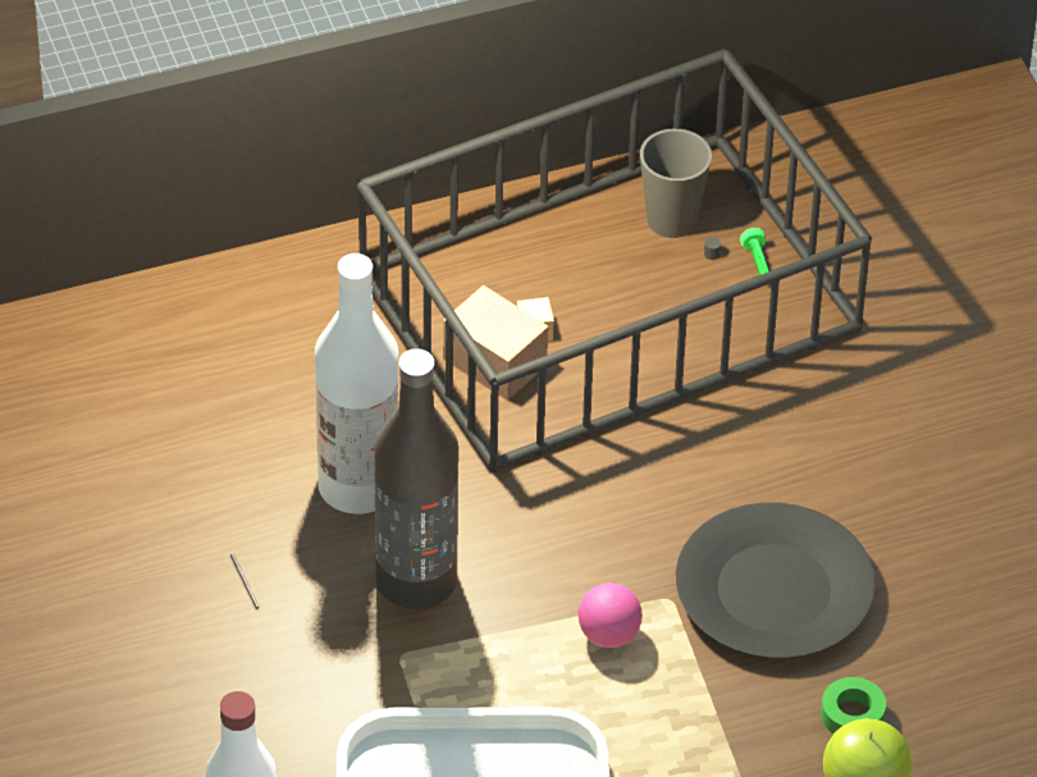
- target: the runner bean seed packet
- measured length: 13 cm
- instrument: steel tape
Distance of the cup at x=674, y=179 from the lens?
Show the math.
True span ≈ 10.6 cm
Opposite edges: (675, 129), (675, 237)
Apparent span = 237 - 129 = 108 px
Focal length ≈ 4830 px
Distance = focal length · true span / apparent span = 4830 · 10.6 / 108 = 474.1 cm
